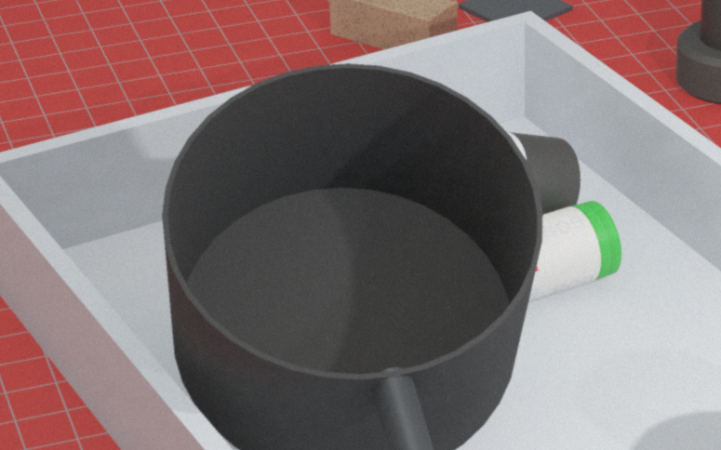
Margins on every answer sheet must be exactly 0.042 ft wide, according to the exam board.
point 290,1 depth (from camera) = 6.2 ft
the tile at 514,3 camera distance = 6.2 ft
